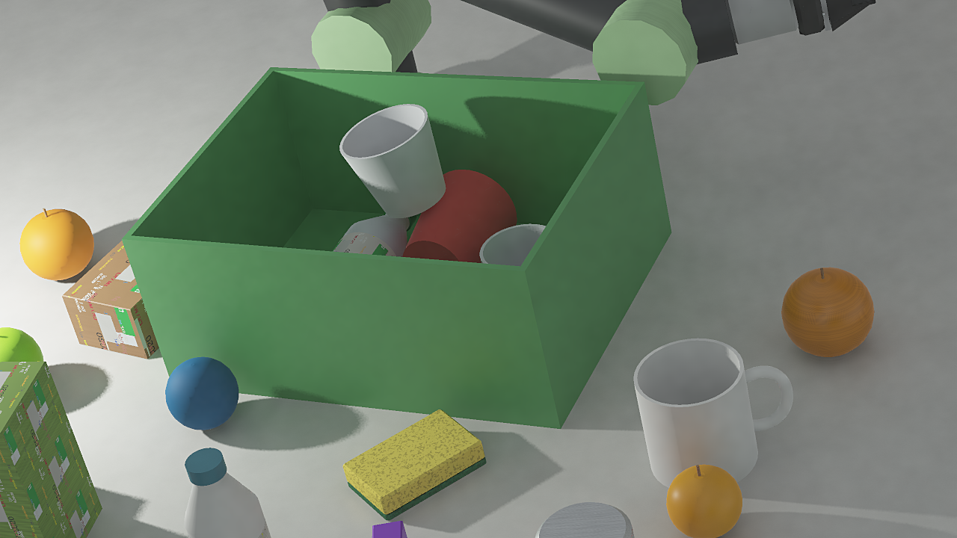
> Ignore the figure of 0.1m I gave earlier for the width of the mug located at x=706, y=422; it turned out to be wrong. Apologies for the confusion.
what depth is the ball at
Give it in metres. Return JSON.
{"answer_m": 2.04}
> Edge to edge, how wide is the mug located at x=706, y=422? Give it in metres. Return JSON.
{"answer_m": 0.13}
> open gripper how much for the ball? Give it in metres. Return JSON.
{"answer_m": 0.07}
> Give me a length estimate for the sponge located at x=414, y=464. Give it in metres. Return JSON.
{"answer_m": 0.11}
